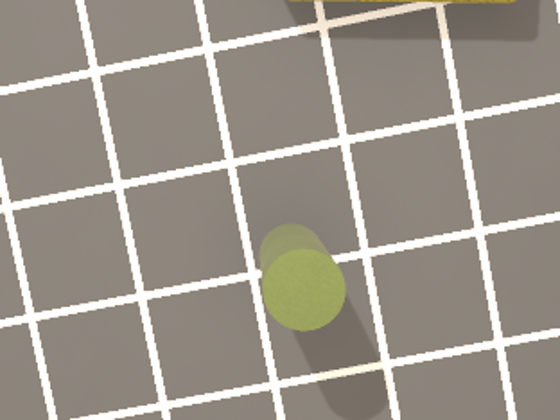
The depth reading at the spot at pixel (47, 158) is 33.4 cm.
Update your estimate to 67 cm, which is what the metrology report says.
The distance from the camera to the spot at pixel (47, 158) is 67 cm.
